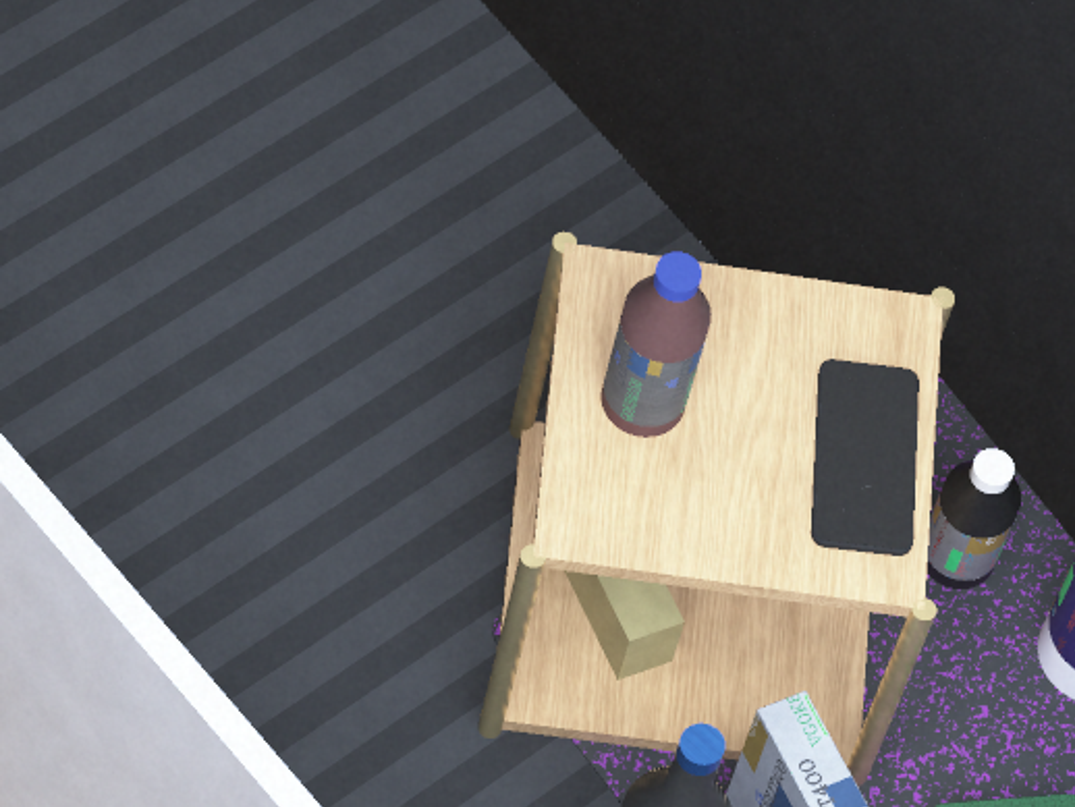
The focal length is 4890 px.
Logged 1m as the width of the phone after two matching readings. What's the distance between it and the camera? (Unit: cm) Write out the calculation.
1m can't be right, so I'll go by the picture.
Real size ≈ 7.0 cm
Endpoints: (814, 455), (915, 459)
Size in the image = √((915 - 814)² + (459 - 455)²) = 101 px
Distance from the camera = focal length × real size / size in the image = 4890 × 7.0 / 101 = 338.9 cm
